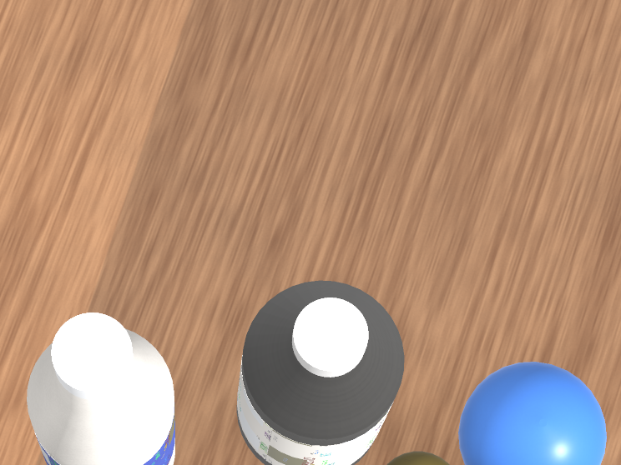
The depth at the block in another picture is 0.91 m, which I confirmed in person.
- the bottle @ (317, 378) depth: 0.97 m.
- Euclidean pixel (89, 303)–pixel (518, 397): 0.21 m.
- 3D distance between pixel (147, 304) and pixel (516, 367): 0.18 m.
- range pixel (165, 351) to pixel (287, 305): 0.14 m.
